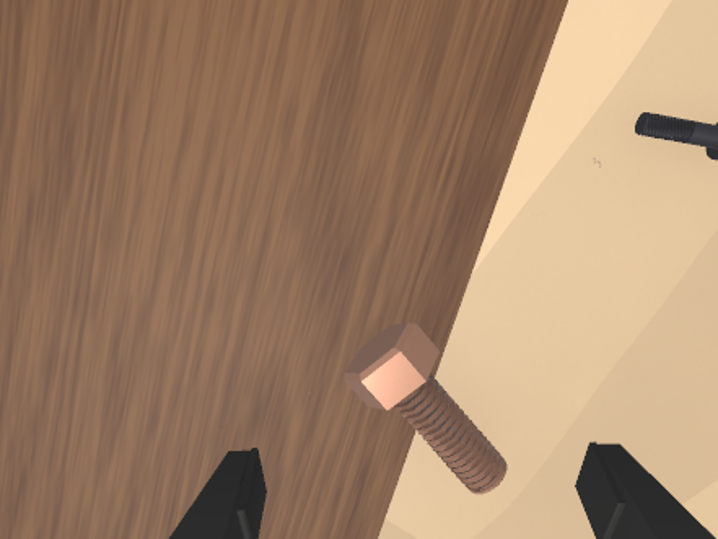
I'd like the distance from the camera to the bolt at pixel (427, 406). 95 mm.
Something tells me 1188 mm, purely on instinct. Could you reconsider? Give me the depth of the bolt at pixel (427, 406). 95 mm.
